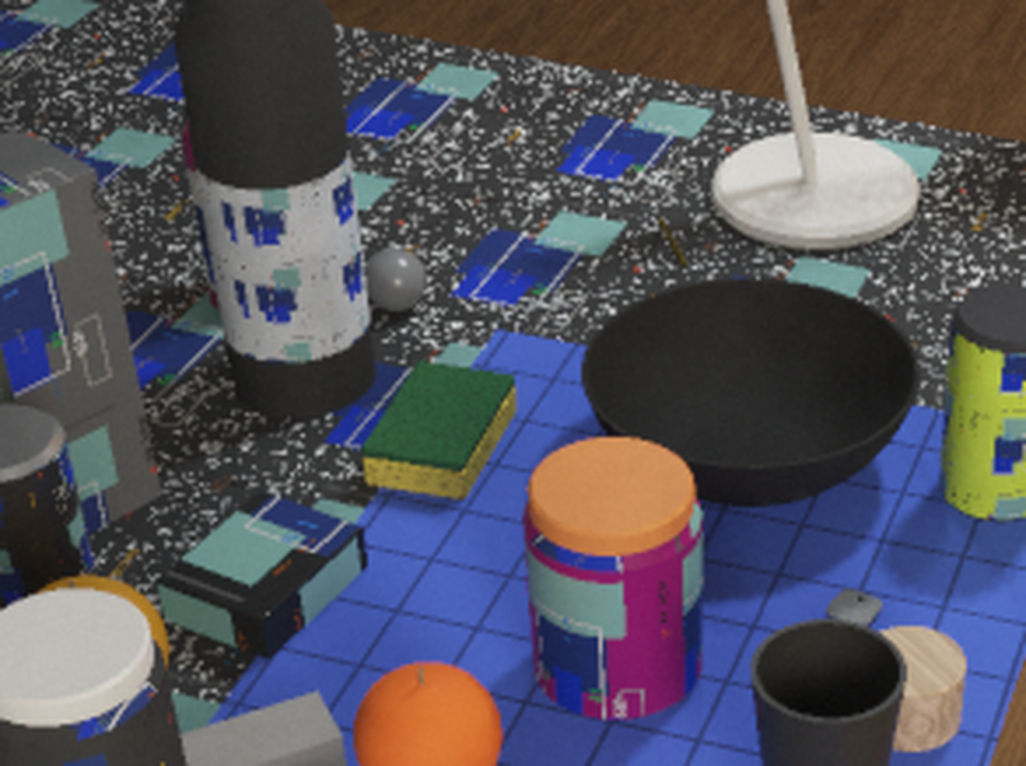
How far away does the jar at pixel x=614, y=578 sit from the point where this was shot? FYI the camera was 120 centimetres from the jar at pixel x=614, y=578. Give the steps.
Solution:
Distance from the camera: about 120.0 cm, as given
So the depth is 120.0 cm.
